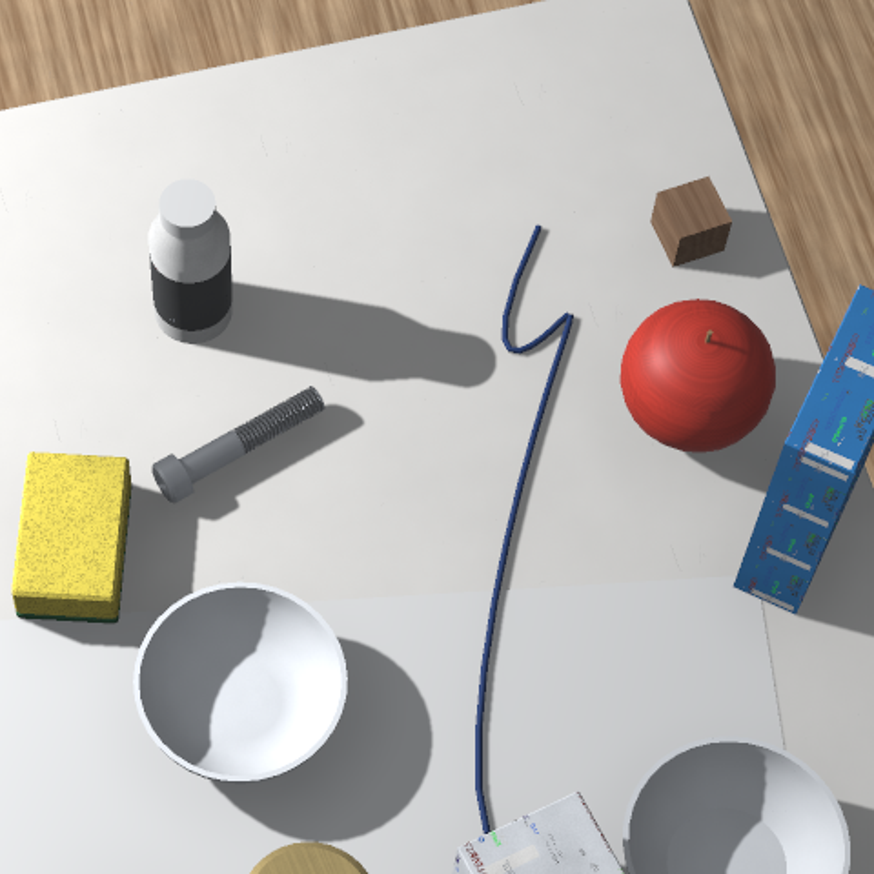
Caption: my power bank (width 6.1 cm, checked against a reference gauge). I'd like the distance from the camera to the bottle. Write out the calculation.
Actual size ~ 4.2 cm
Endpoints: (152, 264), (230, 258)
Apparent size = sqrt((230 - 152)**2 + (264 - 258)**2) = 78 px
Focal length ~ 2770 px
Distance = focal length * actual size / apparent size = 2770 * 4.2 / 78 = 149.2 cm
